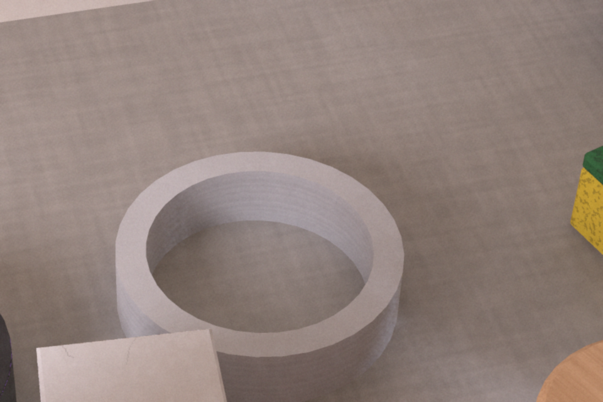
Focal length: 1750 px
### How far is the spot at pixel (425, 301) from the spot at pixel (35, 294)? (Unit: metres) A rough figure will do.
0.13

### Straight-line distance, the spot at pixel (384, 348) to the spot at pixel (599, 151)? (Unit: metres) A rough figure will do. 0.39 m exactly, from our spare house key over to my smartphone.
0.1

